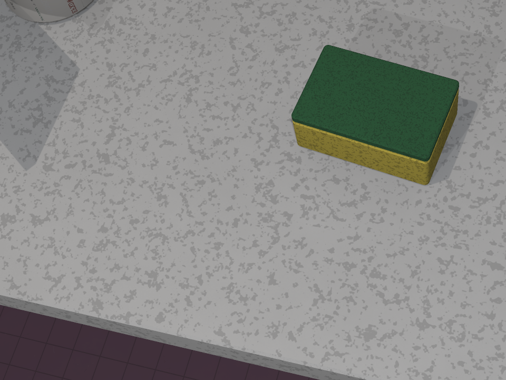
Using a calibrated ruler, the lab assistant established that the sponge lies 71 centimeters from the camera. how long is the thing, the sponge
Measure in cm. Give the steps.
Distance: about 71.0 cm (given)
Edges: (303, 89), (448, 135)
Size in the image = sqrt((448 - 303)^2 + (135 - 89)^2) = 152 px
Focal length: about 980 px
True size = distance * size in the image / focal length = 71.0 * 152 / 980 = 11.0 cm
